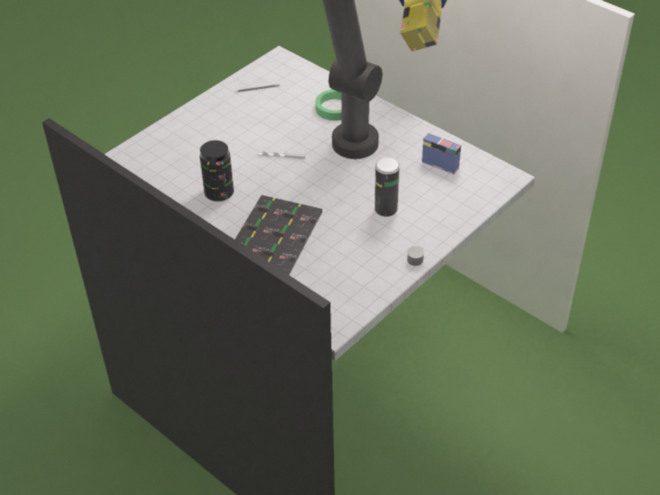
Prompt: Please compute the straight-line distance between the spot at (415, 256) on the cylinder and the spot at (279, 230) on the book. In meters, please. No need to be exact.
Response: 0.3 metres

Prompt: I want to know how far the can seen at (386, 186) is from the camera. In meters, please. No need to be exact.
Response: 2.3 metres

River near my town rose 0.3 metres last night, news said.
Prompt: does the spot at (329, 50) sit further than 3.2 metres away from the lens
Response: yes

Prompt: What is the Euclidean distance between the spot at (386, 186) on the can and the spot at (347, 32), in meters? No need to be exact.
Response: 0.3 metres

